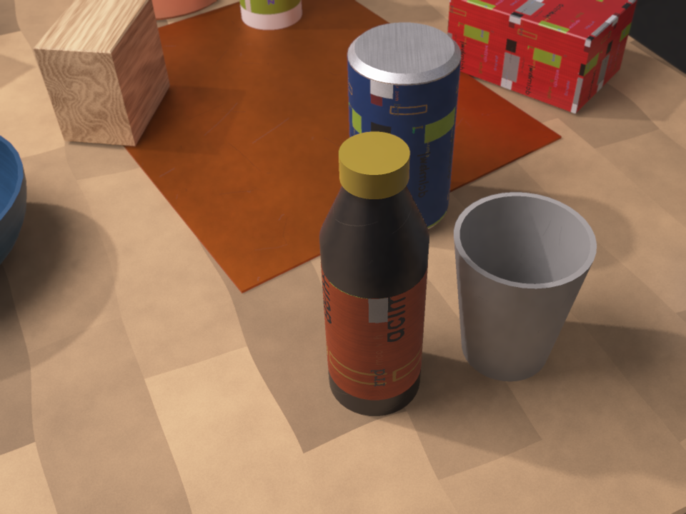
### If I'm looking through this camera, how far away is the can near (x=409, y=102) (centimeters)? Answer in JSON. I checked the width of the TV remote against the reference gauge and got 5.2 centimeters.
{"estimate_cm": 44.4}

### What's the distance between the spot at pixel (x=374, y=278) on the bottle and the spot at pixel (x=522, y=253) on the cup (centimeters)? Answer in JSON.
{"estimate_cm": 12.5}

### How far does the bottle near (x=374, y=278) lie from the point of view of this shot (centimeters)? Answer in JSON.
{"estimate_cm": 34.9}

